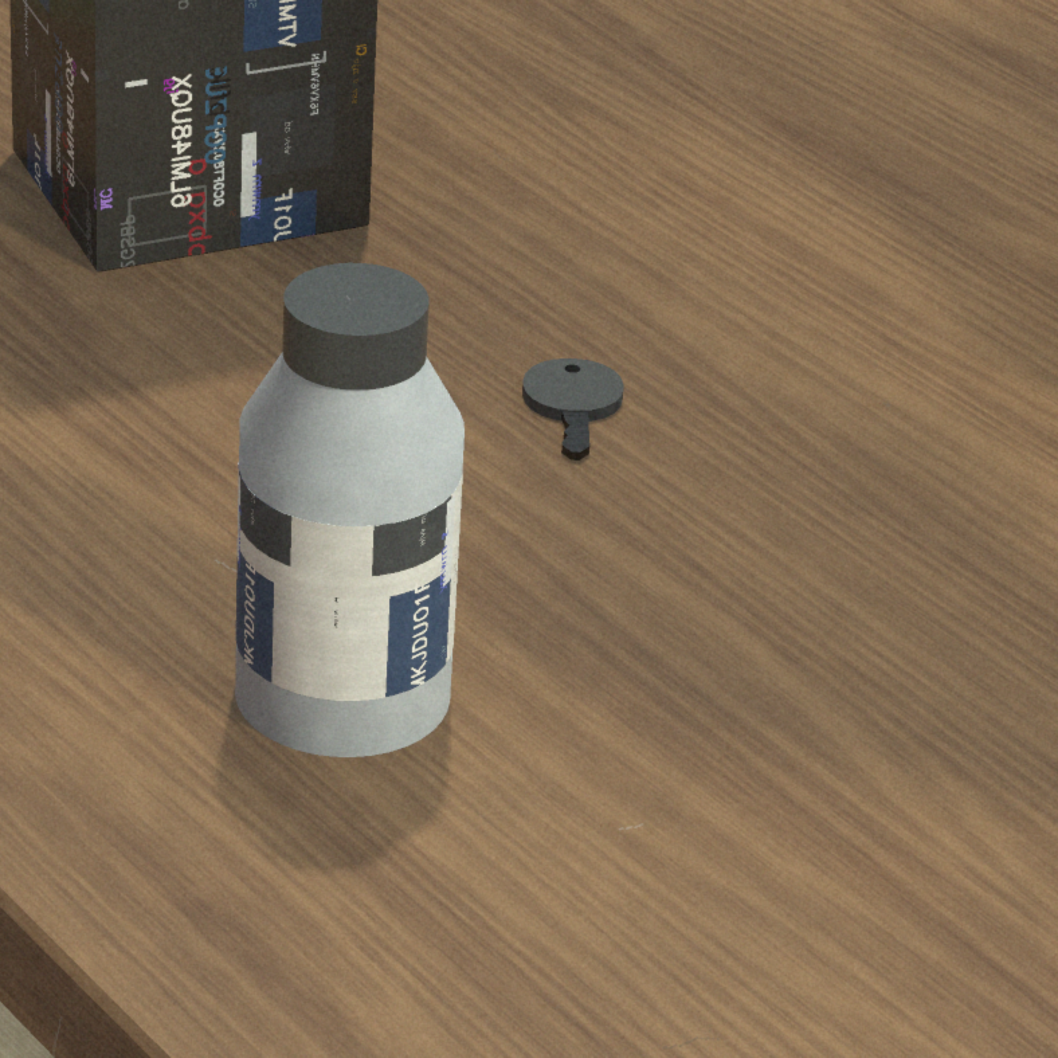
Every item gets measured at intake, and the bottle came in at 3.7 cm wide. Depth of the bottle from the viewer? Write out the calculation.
True span = 3.7 cm (your figure)
Edges: (238, 507), (460, 513)
Span in pixels = √((460 - 238)² + (513 - 507)²) = 222 px
Focal length ≈ 3880 px
Depth = focal length · true span / span in pixels = 3880 · 3.7 / 222 = 64.7 cm
